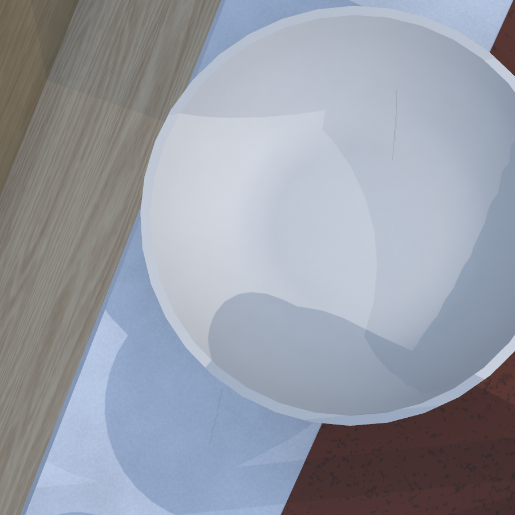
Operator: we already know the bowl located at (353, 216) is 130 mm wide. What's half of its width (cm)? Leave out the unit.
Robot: 6.5
